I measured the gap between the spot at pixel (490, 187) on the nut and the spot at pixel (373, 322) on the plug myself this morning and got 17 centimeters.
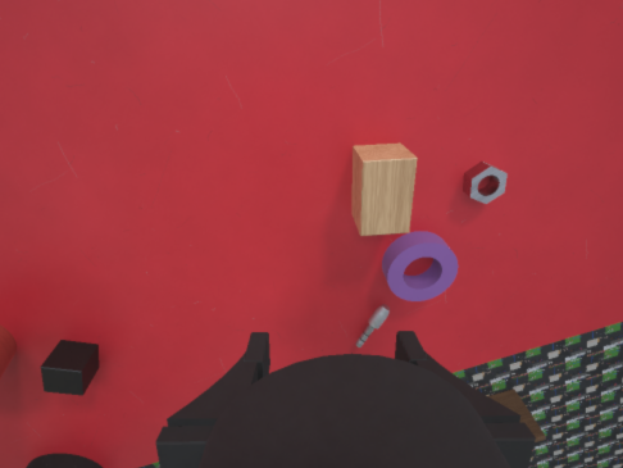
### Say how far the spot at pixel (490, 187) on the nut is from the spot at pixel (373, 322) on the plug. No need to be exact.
17 centimeters

